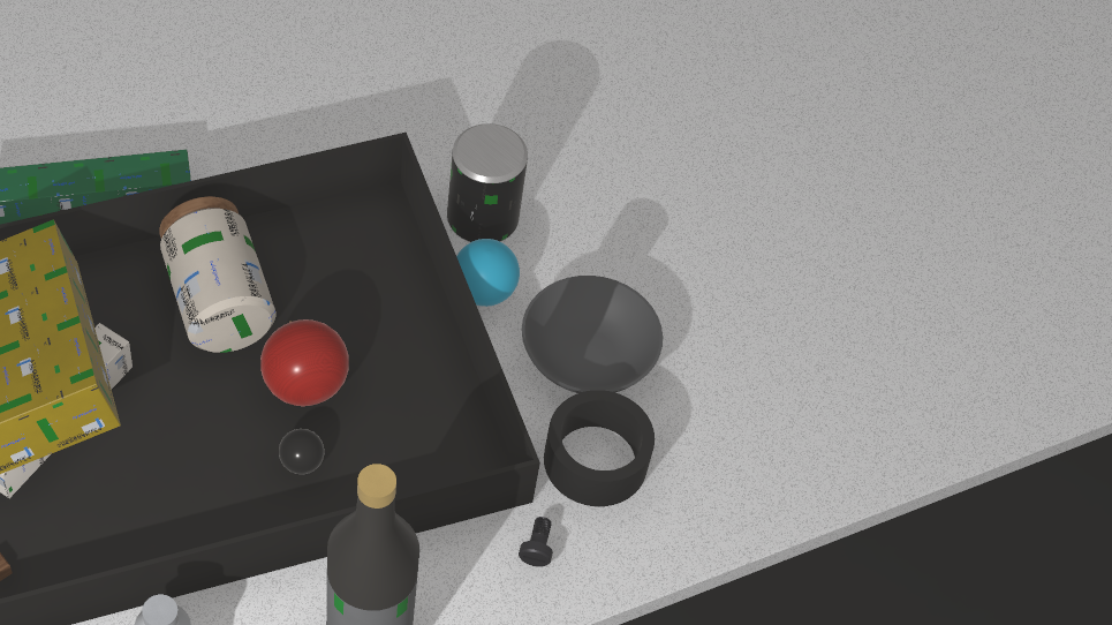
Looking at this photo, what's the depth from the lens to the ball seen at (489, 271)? Looks like 1.96 m.
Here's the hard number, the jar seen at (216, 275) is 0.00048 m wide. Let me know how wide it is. It looks closer to 0.08 m, so I'd double-check that 0.00048 m.
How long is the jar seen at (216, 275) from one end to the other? It's about 0.15 m long.
